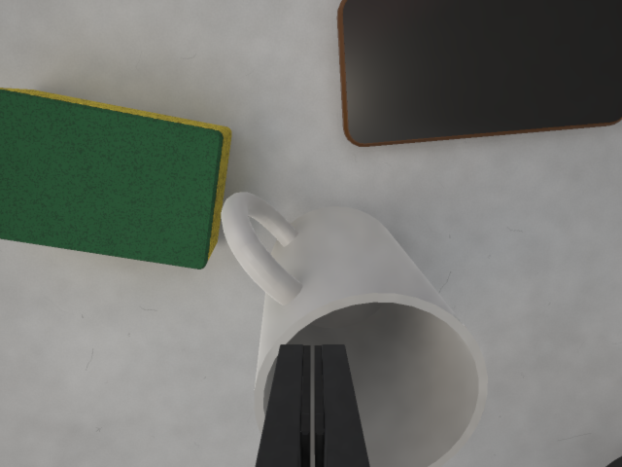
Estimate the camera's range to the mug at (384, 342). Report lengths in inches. 8.4 inches
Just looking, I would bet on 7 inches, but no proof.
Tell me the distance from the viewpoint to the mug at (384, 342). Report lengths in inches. 8.4 inches
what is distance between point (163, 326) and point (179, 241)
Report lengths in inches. 3.1 inches
